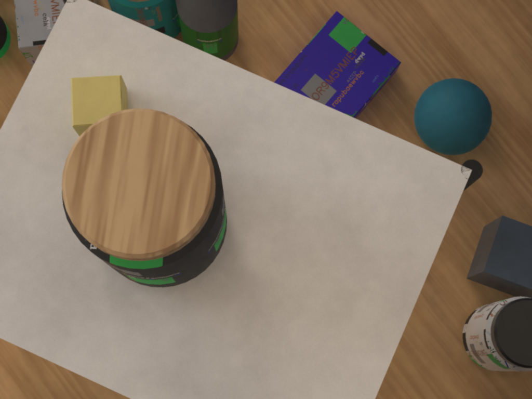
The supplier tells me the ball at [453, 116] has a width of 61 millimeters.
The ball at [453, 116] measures 61 millimeters across.
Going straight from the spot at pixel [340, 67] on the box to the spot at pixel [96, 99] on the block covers 323 millimeters.
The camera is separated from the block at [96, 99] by 532 millimeters.
